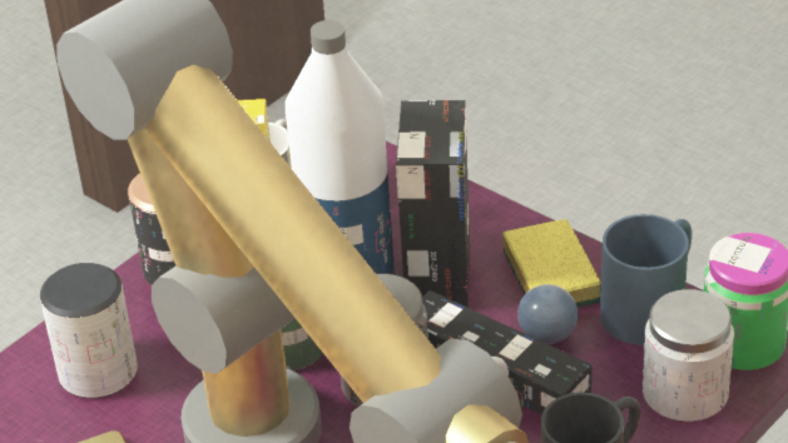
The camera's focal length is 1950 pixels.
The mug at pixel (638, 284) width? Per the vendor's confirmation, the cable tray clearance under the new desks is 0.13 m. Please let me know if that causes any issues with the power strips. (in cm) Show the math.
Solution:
Distance ≈ 180.8 cm
Endpoints: (602, 274), (685, 284)
Size in the image = √((685 − 602)² + (284 − 274)²) = 84 px
Physical size = distance × size in the image ÷ focal length = 180.8 × 84 ÷ 1950 = 7.8 cm
